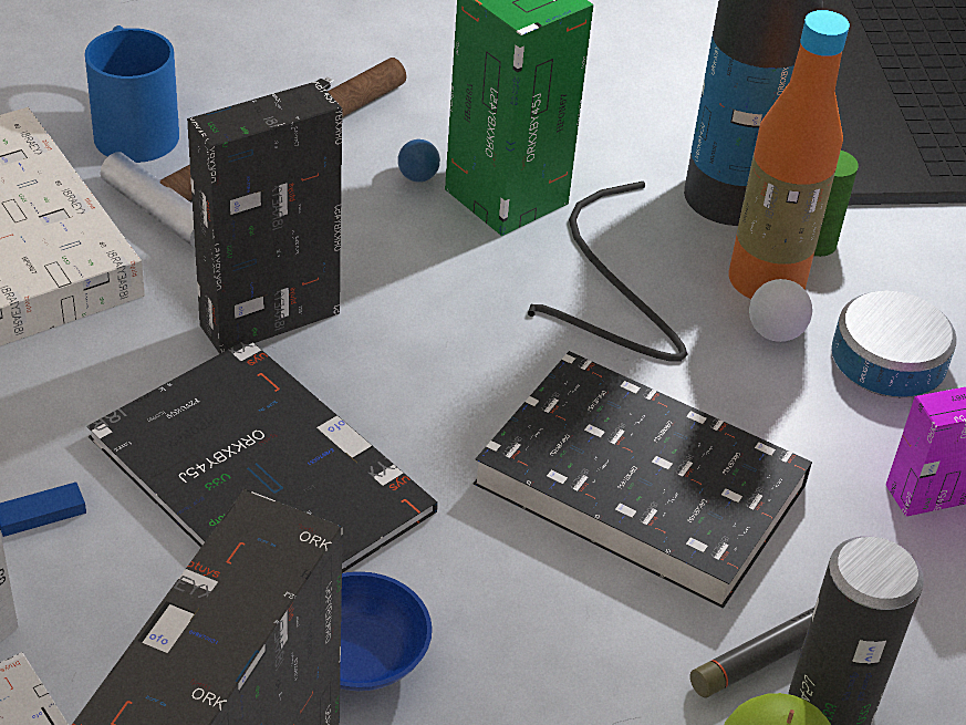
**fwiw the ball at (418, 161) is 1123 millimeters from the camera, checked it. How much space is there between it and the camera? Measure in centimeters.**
According to the information above, 112.3 cm.

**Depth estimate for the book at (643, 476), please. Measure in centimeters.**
The camera is 94.4 cm from the book at (643, 476).

